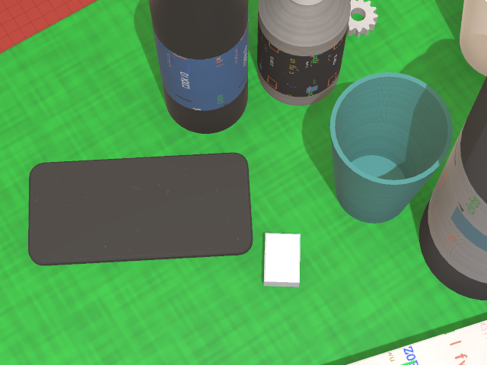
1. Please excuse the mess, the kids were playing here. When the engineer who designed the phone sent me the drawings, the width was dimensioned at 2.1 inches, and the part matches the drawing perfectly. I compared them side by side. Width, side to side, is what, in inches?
2.1 inches
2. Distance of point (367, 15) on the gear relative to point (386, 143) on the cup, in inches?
approximately 3.1 inches
